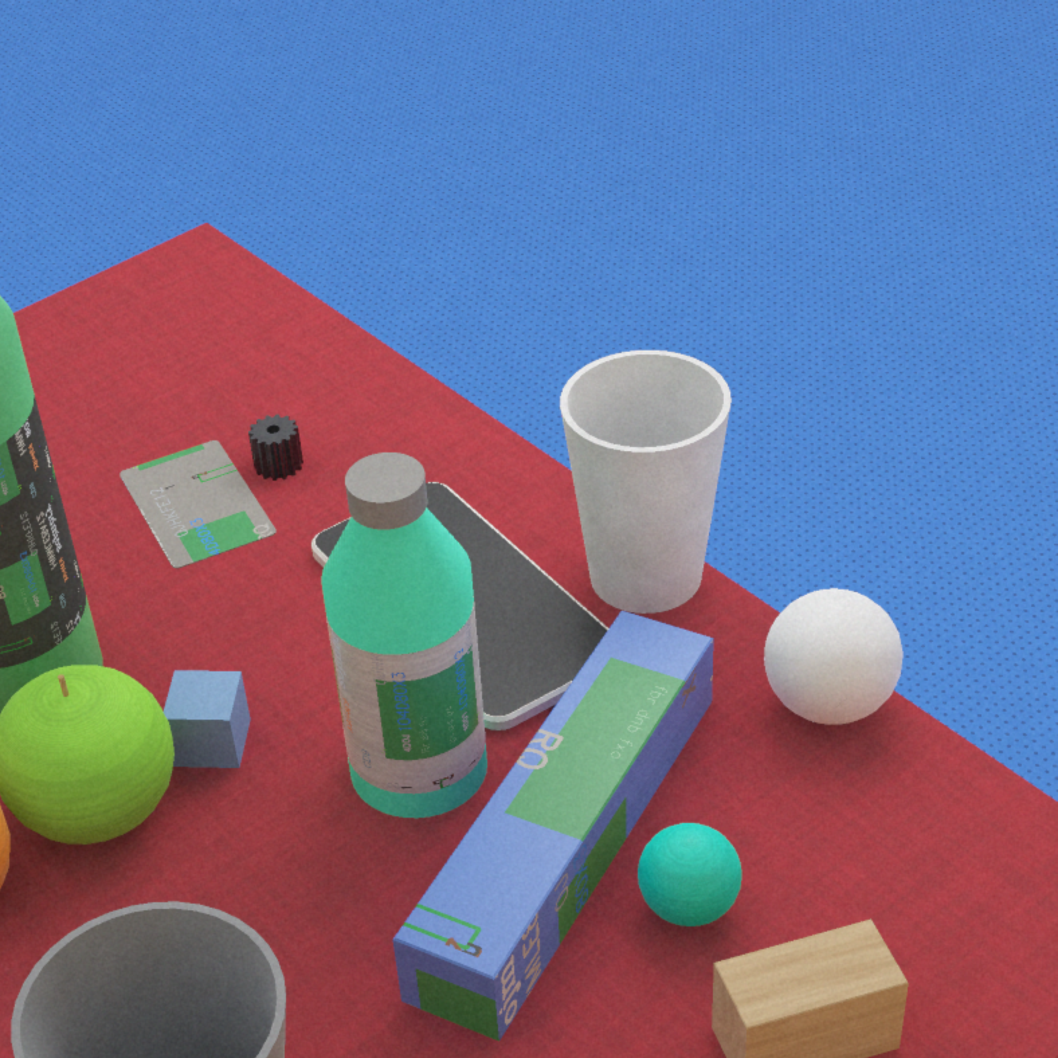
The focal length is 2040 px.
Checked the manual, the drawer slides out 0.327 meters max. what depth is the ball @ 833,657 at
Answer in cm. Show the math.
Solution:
Real size ≈ 5.5 cm
Edge pixels: (786, 703), (881, 608)
Size in pixels = √((881 - 786)² + (703 - 608)²) = 134 px
Depth = focal length × real size / size in pixels = 2040 × 5.5 / 134 = 83.7 cm
